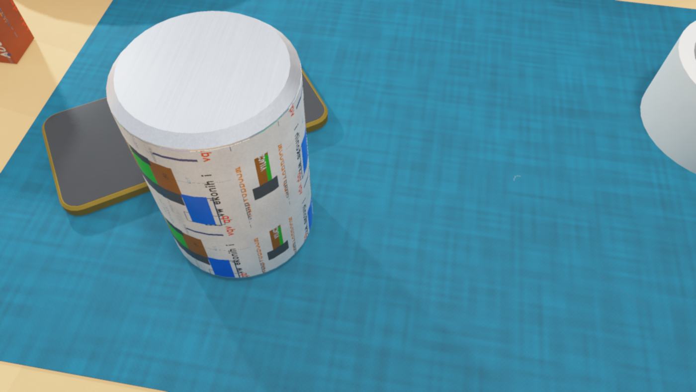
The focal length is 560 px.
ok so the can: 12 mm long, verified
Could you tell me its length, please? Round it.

That 12 mm doesn't fit this picture. I'd estimate 12 cm.

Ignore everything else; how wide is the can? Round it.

7 cm.

